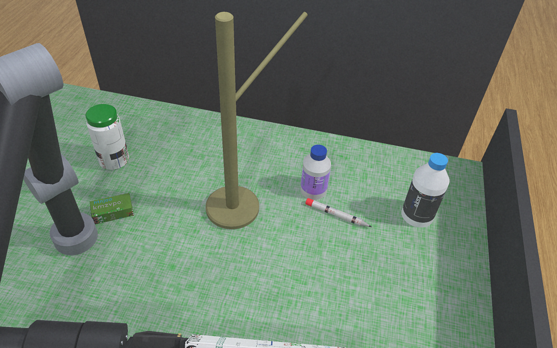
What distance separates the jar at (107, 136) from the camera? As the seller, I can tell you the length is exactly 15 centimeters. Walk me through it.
Physical size = 15.0 cm (given)
Endpoints: (98, 104), (115, 168)
Apparent size = sqrt((115 - 98)^2 + (168 - 104)^2) = 66 px
Focal length: about 490 px
Distance = focal length * physical size / apparent size = 490 * 15.0 / 66 = 111.4 cm
